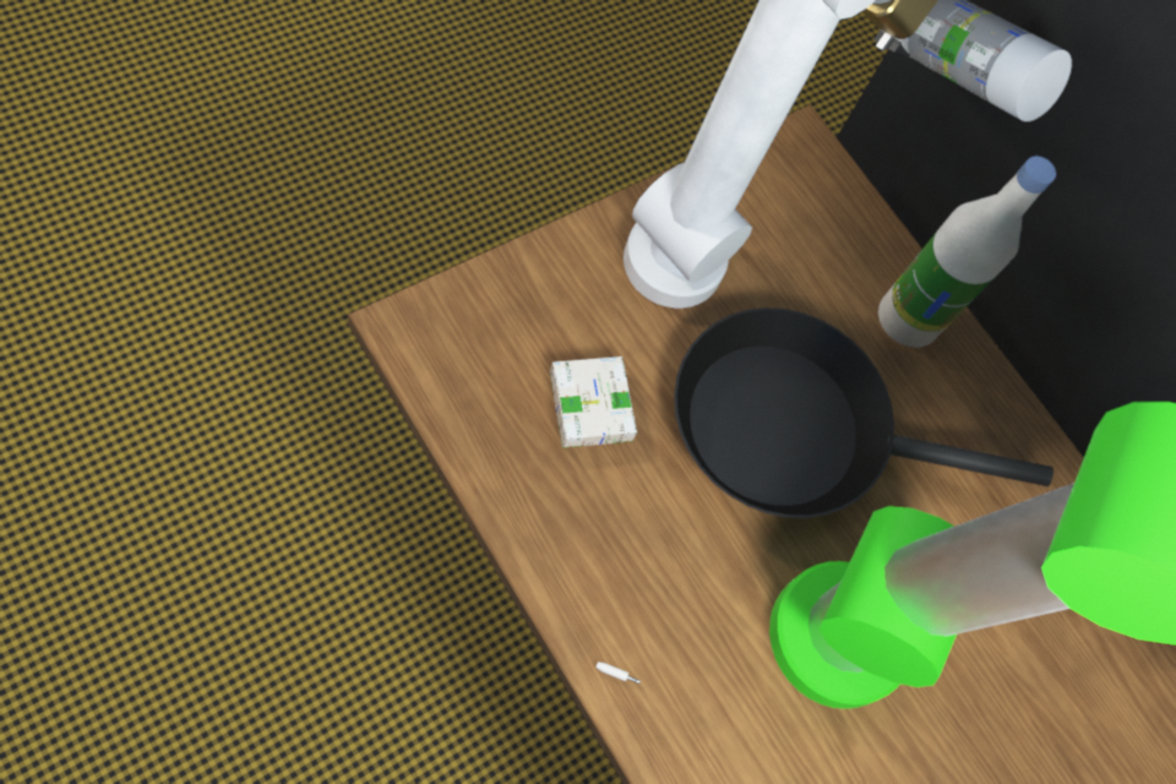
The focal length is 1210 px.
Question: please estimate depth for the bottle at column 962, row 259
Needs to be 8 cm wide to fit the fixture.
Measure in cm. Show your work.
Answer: Real size ~ 7.5 cm
Endpoints: (943, 224), (996, 275)
Size in pixels = sqrt((996 - 943)**2 + (275 - 224)**2) = 74 px
Depth = focal length * real size / size in pixels = 1210 * 7.5 / 74 = 122.6 cm
